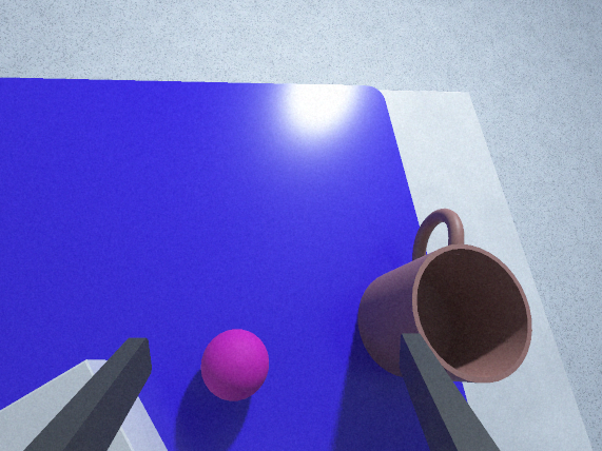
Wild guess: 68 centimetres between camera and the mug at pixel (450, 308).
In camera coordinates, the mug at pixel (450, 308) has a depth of 31 centimetres.
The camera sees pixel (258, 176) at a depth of 31 centimetres.
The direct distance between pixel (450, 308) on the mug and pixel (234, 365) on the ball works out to 18 centimetres.
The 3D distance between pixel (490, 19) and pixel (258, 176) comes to 152 centimetres.
